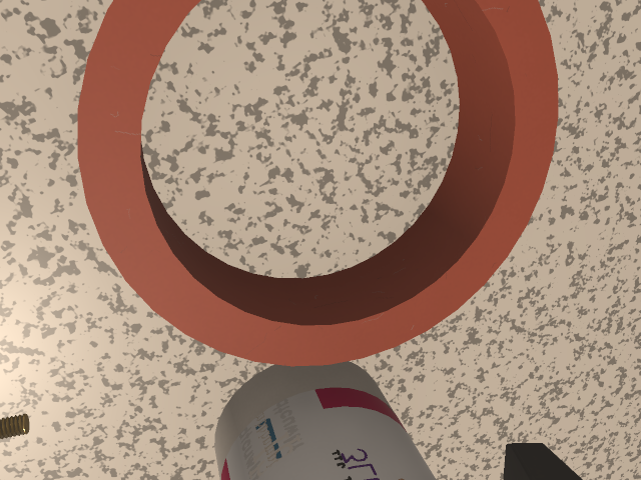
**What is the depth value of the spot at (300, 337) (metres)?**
0.128 m.

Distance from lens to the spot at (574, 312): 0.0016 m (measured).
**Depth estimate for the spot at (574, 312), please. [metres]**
That 0.0016 m doesn't fit this picture. I'd estimate 0.181 m.

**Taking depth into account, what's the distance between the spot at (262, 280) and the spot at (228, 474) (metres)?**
0.047 m.

